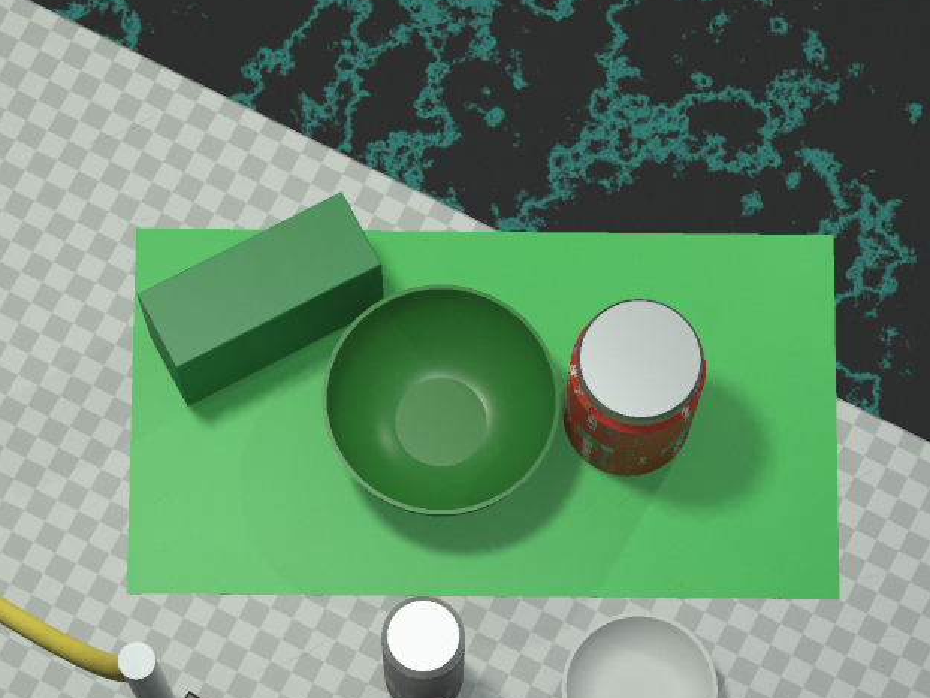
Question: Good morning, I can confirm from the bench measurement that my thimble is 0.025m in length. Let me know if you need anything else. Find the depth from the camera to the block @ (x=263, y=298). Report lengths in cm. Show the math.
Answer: Actual size ~ 15.7 cm
Opposite edges: (158, 352), (370, 244)
Size in the image = sqrt((370 - 158)**2 + (352 - 244)**2) = 238 px
Focal length ~ 2870 px
Distance = focal length * actual size / size in the image = 2870 * 15.7 / 238 = 189.3 cm
